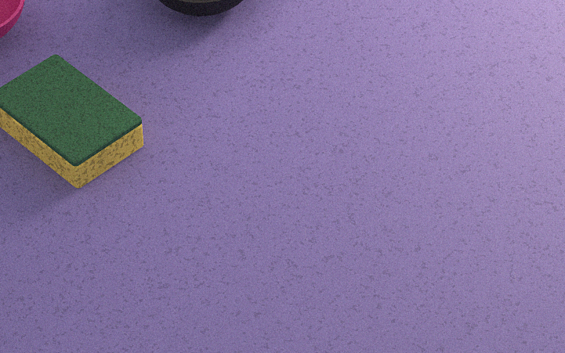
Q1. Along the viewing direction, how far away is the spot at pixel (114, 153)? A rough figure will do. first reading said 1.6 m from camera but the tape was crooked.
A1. about 1.4 m

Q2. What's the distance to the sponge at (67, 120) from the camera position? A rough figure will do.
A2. about 1.4 m

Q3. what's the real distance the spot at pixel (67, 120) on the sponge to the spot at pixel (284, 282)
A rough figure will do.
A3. about 0.2 m

